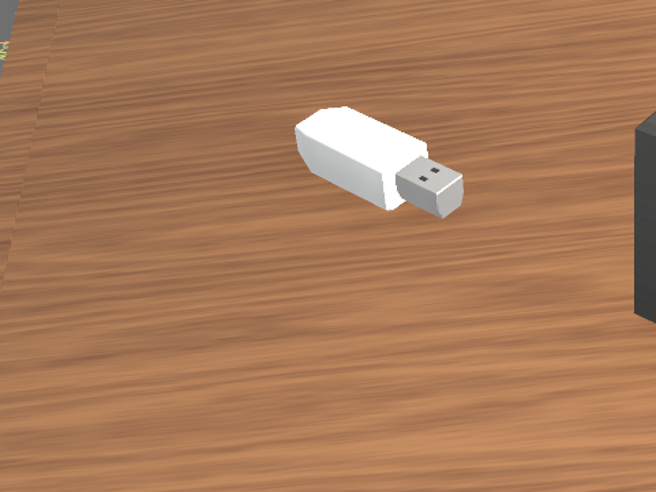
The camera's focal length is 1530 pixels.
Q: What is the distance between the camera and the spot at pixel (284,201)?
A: It's roughly 33 cm from the lens.
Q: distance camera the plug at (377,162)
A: 31.8 cm from the camera.
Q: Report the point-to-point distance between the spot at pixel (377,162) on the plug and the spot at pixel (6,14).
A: 68.9 cm
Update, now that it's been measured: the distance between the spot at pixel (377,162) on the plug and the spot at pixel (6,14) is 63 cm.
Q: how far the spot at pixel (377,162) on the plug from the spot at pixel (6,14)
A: The answer is 63 cm.
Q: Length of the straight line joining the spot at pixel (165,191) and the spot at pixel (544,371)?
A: It comes to 9.2 cm.
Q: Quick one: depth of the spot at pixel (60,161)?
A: Depth: 32.1 cm.
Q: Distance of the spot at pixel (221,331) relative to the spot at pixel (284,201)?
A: 3.8 cm
